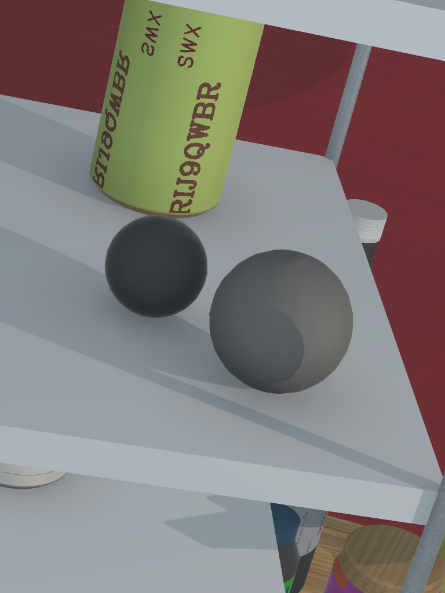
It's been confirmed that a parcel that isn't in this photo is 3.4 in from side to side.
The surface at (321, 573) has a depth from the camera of 44.1 in.
